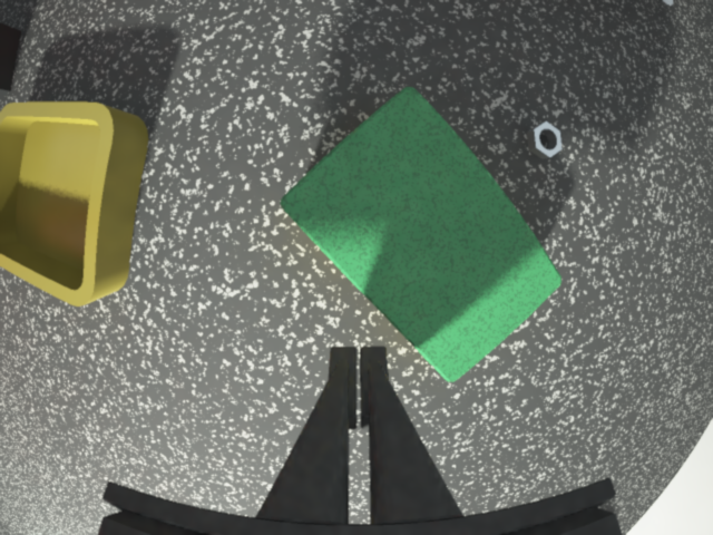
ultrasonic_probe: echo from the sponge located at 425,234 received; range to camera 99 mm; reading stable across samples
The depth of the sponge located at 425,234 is 99 mm.
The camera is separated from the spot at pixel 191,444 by 145 mm.
